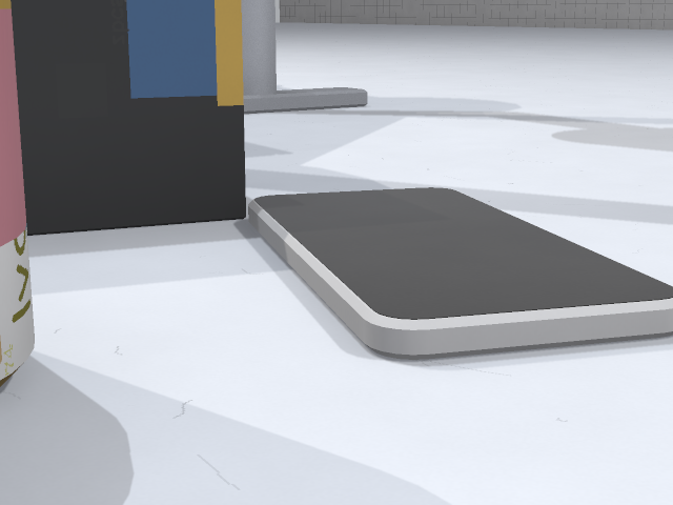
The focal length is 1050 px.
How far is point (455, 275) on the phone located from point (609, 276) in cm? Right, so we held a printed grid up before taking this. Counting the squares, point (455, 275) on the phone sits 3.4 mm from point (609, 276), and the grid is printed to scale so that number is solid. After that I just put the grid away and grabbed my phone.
It looks closer to 3.4 cm, so I'd double-check that 3.4 mm.
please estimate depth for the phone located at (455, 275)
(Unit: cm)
About 23.6 cm
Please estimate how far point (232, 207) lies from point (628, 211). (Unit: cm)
About 13.2 cm
